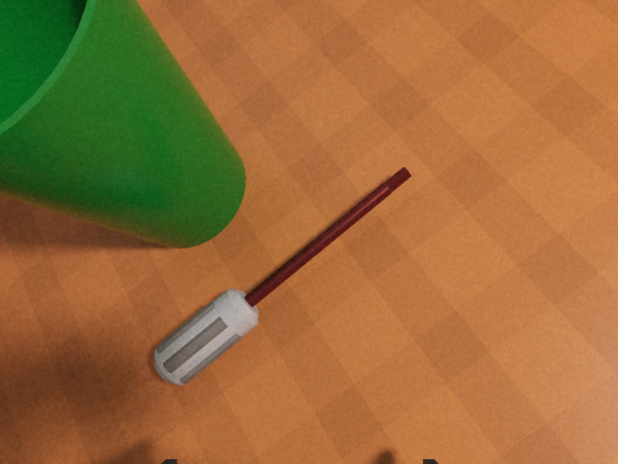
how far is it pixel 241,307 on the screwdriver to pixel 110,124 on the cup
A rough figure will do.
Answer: approx. 8cm
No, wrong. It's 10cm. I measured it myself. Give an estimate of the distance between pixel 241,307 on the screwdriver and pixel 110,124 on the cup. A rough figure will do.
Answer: 10cm
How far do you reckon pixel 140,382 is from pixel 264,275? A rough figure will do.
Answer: approx. 8cm
